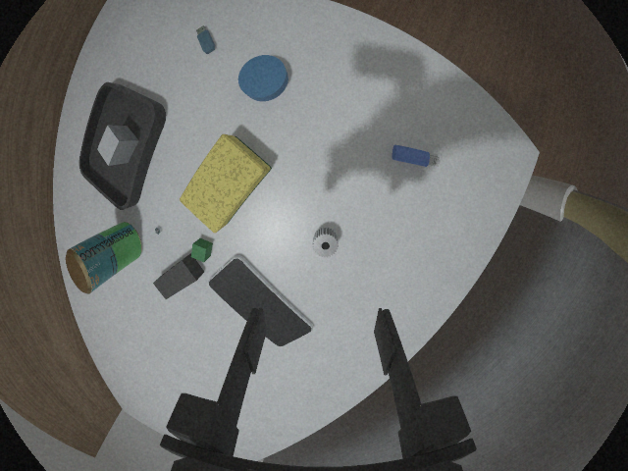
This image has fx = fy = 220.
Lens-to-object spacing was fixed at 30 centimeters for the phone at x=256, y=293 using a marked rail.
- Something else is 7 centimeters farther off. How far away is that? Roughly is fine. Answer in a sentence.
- It works out to 37 centimeters.
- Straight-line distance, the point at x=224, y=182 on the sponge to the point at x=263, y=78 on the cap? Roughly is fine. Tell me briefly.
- 12 centimeters
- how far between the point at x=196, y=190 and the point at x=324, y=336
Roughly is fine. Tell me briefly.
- Straight line: 28 centimeters.
